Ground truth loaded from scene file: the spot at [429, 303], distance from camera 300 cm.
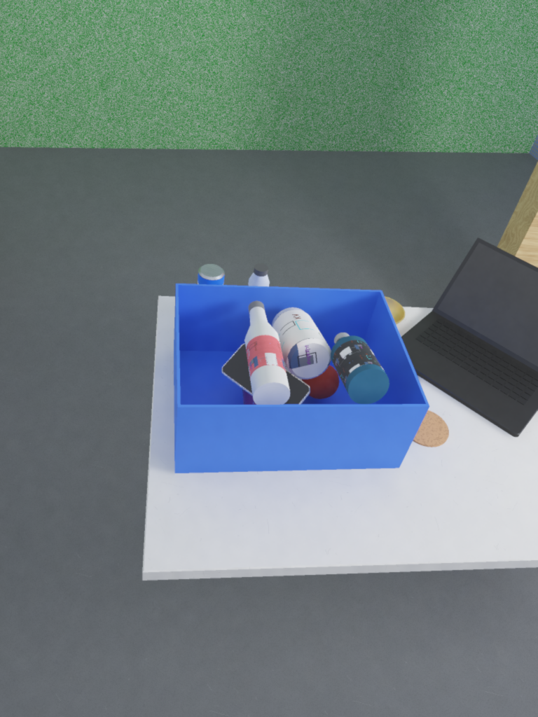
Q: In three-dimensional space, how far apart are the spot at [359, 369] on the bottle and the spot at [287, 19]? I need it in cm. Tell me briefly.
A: Straight line: 317.4 centimetres.
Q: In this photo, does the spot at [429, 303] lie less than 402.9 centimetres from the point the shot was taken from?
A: yes
